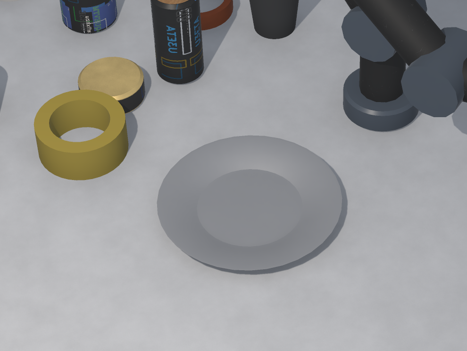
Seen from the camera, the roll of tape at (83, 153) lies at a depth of 1.94 metres.
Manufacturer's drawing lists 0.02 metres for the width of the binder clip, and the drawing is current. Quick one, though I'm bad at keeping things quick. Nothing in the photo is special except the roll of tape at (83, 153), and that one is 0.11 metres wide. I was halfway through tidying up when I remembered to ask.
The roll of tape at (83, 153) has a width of 0.11 metres.
